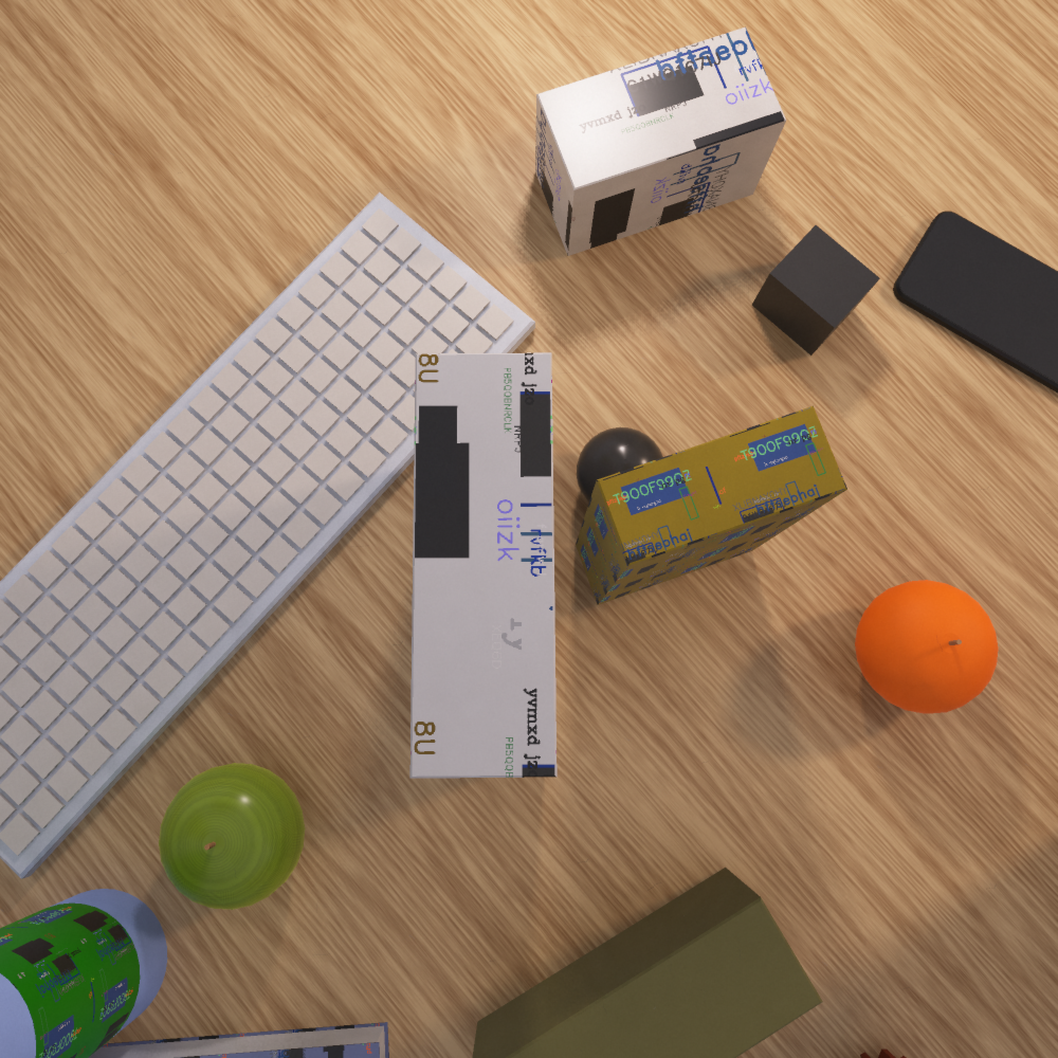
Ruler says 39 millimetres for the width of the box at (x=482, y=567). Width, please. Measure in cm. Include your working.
Actual size = 3.9 cm, as given
Answer: 3.9 cm
